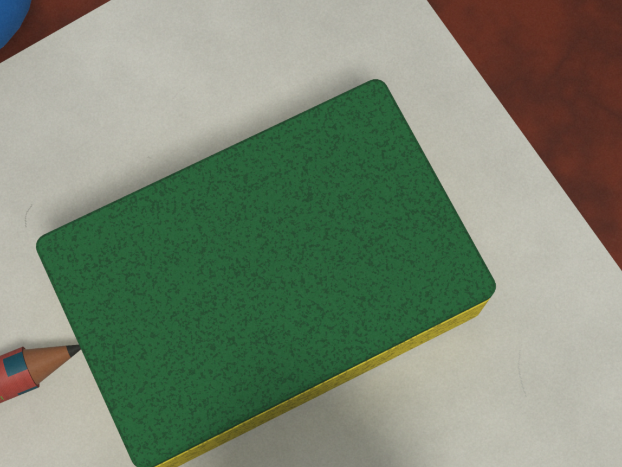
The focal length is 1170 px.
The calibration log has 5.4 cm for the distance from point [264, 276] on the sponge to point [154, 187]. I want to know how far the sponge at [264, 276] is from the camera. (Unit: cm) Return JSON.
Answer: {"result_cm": 43.3}
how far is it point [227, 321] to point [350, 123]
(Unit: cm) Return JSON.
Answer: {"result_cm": 8.9}
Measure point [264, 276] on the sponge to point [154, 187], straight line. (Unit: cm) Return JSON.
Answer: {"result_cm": 5.4}
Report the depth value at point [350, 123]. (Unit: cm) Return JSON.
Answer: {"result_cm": 44.8}
